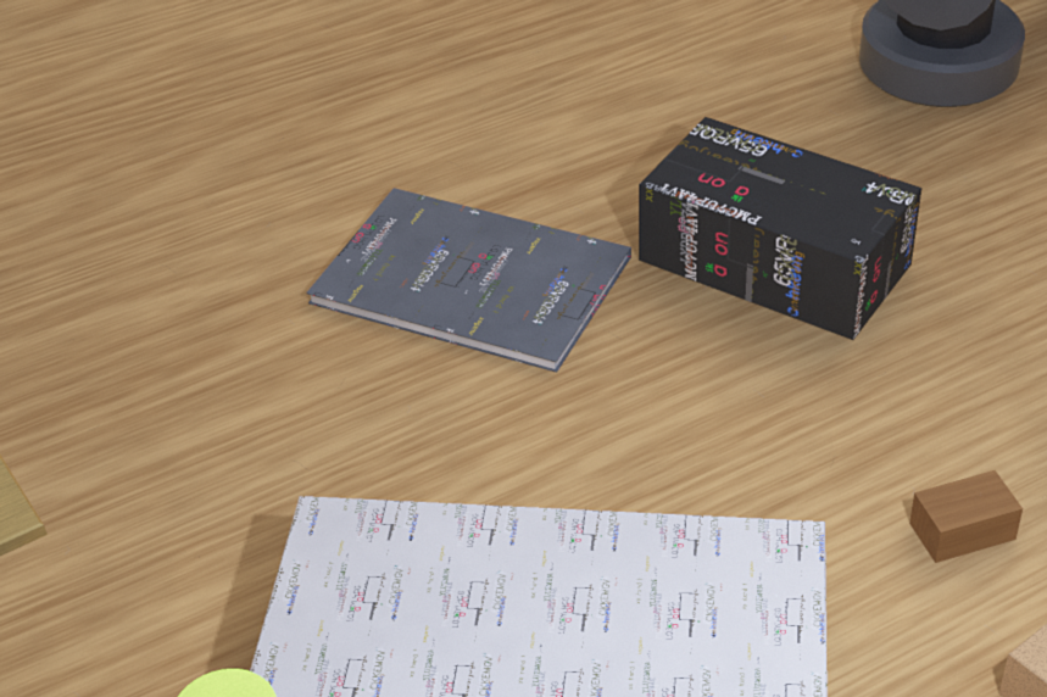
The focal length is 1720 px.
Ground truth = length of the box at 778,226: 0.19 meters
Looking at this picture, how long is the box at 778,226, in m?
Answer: I'll go with the given 0.19 meters.
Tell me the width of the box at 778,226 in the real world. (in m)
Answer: 0.11 meters wide.
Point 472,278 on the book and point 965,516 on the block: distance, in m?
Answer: I get 0.39 meters.
